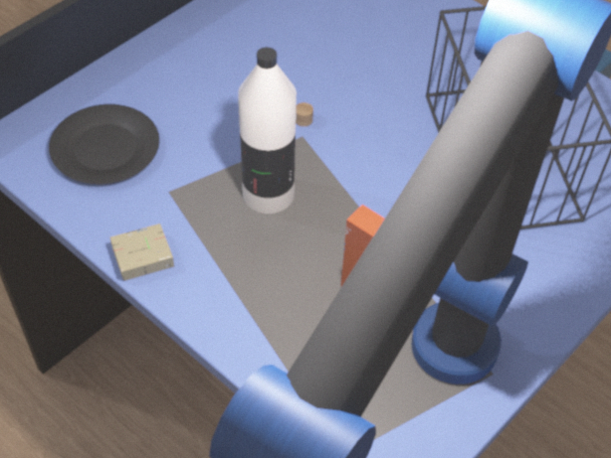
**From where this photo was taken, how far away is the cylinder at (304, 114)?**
The depth is 68.3 inches.

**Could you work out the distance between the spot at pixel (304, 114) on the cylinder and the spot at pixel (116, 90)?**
14 inches

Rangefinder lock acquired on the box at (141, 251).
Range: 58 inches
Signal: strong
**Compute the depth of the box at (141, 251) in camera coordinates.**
58 inches from the camera.

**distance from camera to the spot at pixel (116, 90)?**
It's 67.9 inches away.

